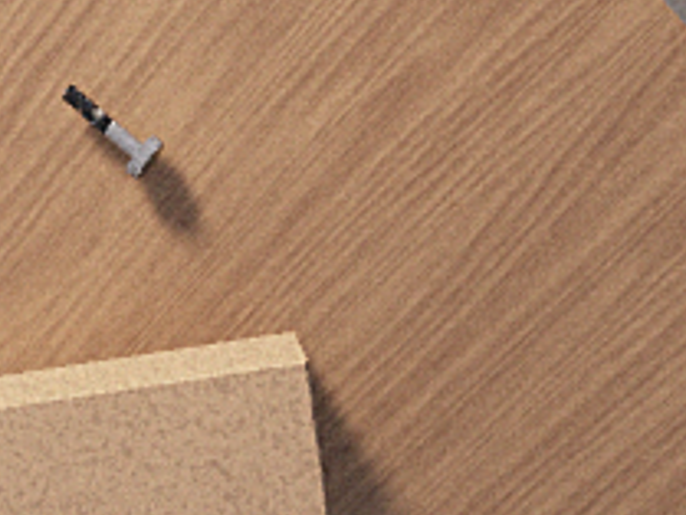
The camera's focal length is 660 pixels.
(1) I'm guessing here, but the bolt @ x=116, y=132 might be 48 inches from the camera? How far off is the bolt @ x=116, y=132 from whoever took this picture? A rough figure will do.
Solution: 8 inches
